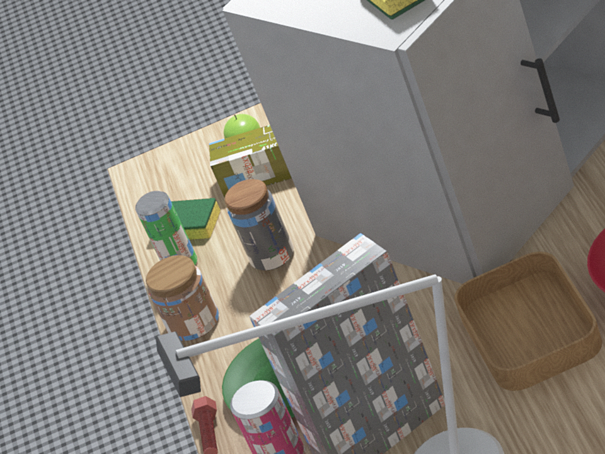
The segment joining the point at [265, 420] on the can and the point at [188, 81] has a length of 2.2 meters.
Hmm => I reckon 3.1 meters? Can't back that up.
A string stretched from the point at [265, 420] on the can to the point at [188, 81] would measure 2.2 meters.
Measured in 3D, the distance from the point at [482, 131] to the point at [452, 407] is 0.4 meters.
